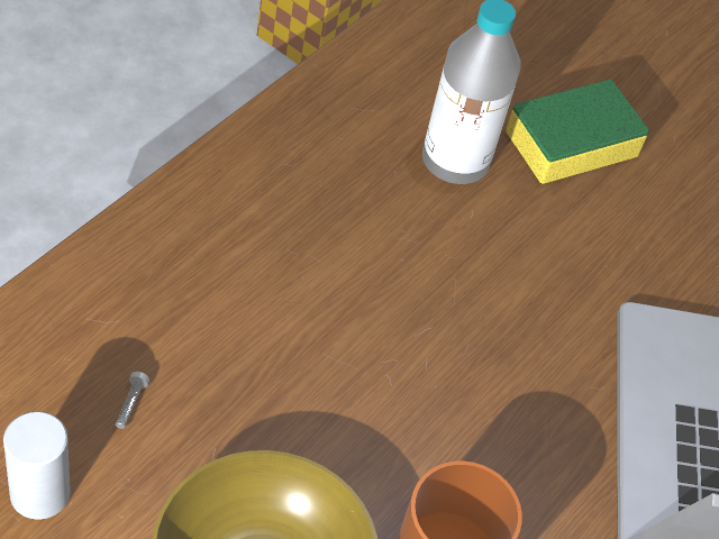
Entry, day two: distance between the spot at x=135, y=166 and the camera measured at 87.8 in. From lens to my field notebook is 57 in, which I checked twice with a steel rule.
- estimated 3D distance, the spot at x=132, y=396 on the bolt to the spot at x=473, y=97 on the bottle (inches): 15.1
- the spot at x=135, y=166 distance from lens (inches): 87.8
